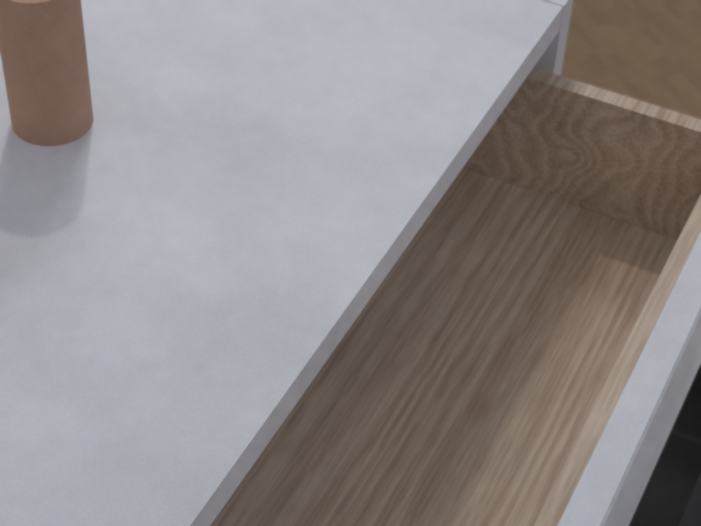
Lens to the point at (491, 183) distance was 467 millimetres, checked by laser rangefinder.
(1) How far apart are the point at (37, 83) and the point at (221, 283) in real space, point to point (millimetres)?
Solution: 71 millimetres
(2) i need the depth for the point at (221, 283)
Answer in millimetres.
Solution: 341 millimetres
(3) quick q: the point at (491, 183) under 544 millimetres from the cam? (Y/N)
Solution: Y
